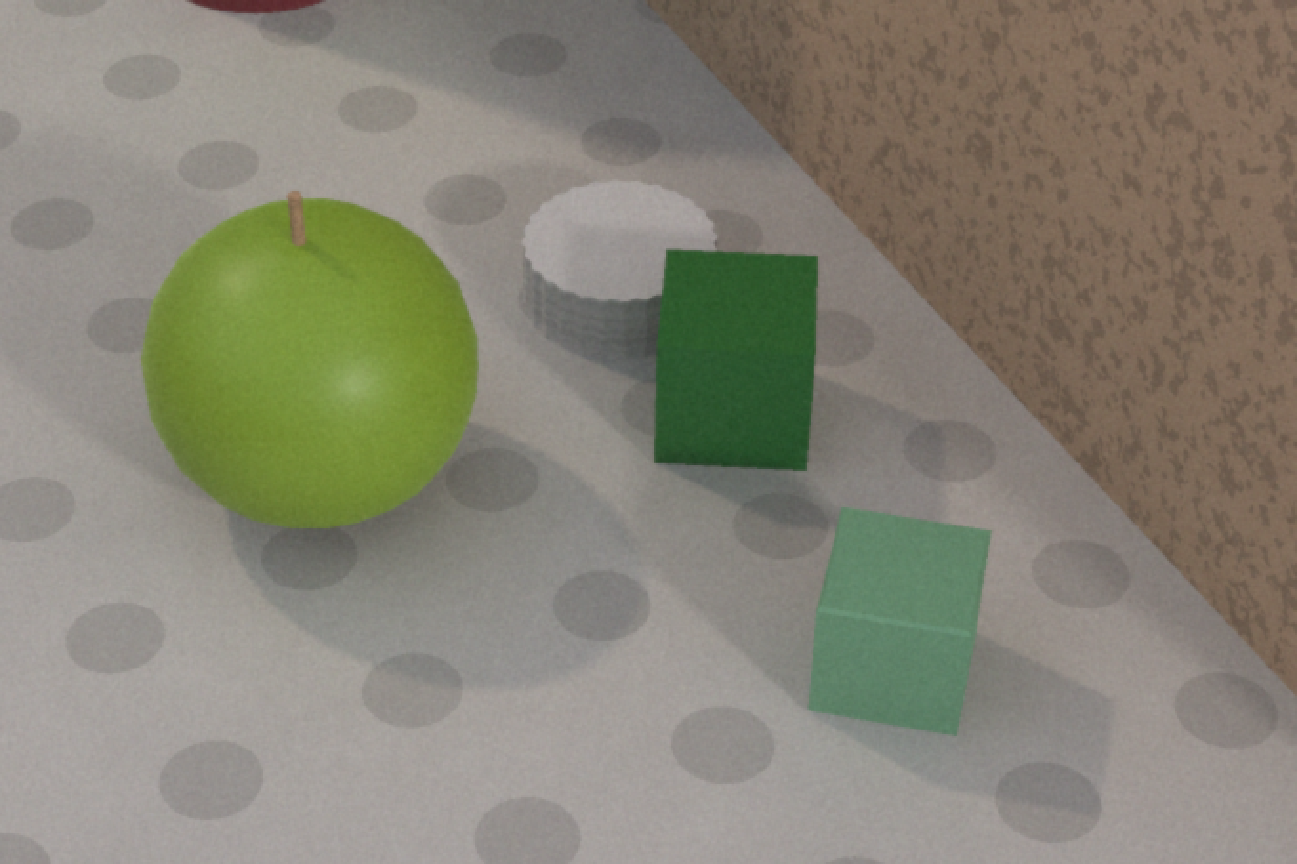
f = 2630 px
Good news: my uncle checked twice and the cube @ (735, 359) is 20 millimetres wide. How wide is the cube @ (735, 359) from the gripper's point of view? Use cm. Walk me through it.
Actual size = 2.0 cm (from the question)
There's nothing to calculate: the width is 2.0 cm.
